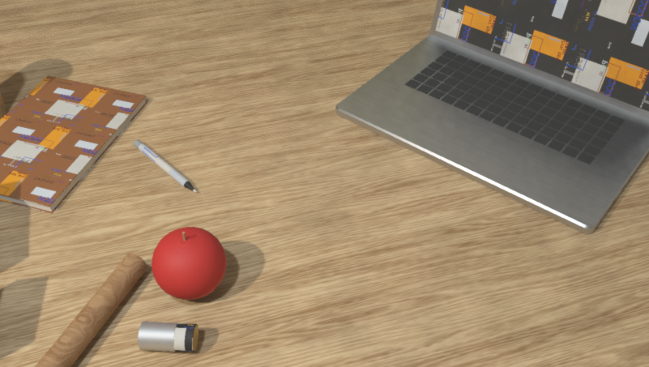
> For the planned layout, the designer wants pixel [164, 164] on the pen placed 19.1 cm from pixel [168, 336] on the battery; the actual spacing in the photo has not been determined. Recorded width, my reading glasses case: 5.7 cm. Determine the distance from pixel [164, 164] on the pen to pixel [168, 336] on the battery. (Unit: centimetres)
25.8 centimeters.
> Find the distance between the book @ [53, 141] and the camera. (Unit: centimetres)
85.6 centimeters.
